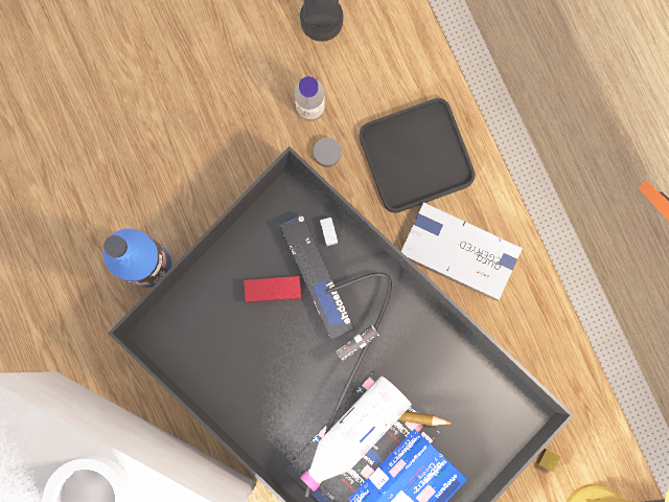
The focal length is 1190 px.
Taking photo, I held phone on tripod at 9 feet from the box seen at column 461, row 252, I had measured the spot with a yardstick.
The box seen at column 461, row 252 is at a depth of 9 feet.
